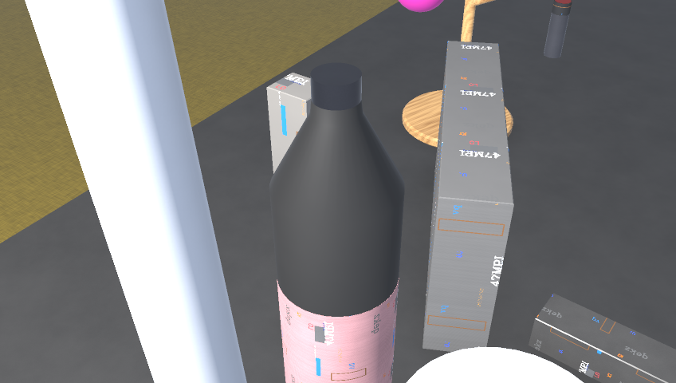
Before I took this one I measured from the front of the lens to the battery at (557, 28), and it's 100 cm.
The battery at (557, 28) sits 100 cm from the camera.
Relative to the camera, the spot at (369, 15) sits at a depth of 370.6 cm.
